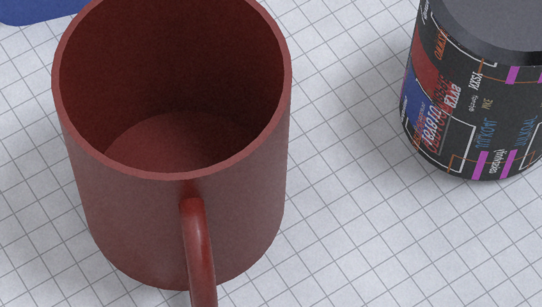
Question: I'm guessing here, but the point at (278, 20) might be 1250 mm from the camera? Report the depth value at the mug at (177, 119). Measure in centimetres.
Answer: 59.8 cm

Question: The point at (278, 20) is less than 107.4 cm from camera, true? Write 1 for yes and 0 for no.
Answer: 1

